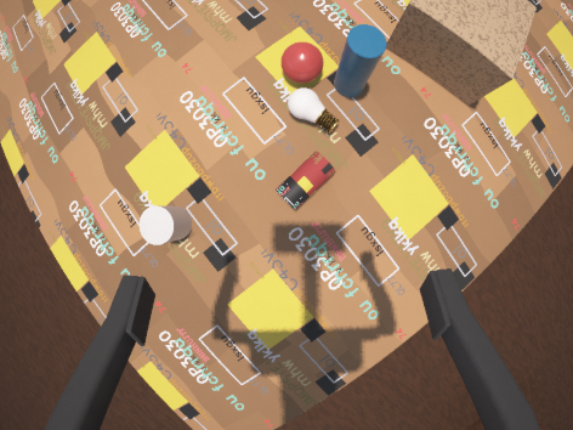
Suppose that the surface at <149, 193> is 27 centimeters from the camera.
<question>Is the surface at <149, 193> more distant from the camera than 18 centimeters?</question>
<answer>Yes</answer>
